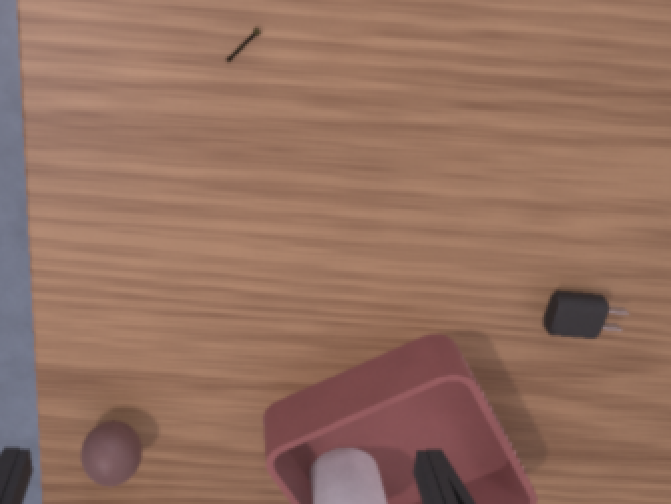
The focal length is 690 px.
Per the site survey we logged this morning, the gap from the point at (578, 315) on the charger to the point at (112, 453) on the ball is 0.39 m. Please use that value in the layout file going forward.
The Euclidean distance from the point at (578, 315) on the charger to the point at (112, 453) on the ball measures 0.39 m.
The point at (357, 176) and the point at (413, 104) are 0.07 m apart.
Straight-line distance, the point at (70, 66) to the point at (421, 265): 0.31 m.
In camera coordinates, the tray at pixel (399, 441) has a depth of 0.66 m.
